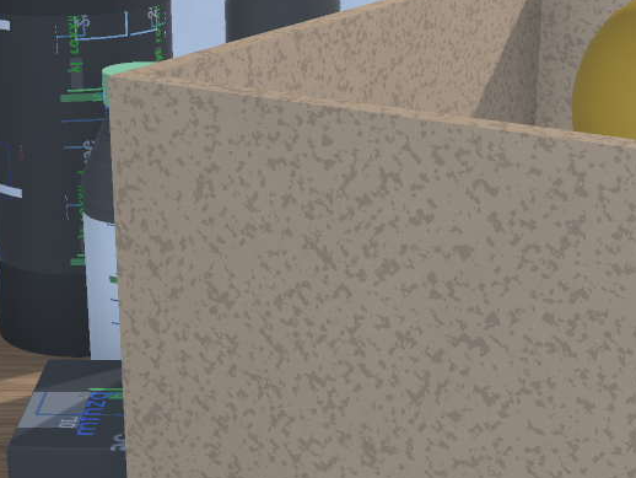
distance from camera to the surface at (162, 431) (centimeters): 43.3
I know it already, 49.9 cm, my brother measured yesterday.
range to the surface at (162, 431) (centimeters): 49.9
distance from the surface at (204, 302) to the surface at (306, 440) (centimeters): 5.7
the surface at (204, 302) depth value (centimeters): 47.2
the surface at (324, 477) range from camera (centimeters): 46.5
